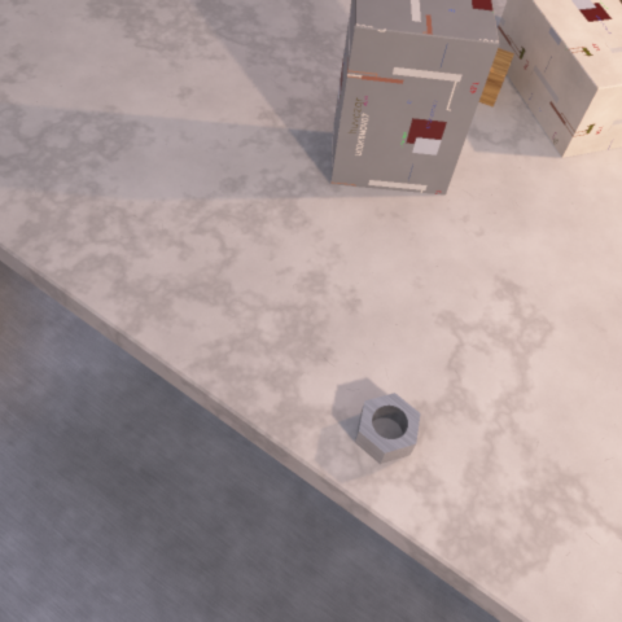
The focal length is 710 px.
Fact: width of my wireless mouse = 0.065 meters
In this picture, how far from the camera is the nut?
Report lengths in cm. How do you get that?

Actual span: about 3.8 cm
Edges: (360, 422), (416, 434)
Apparent span = sqrt((416 - 360)^2 + (434 - 422)^2) = 57 px
Depth = focal length * actual span / apparent span = 710 * 3.8 / 57 = 47.3 cm
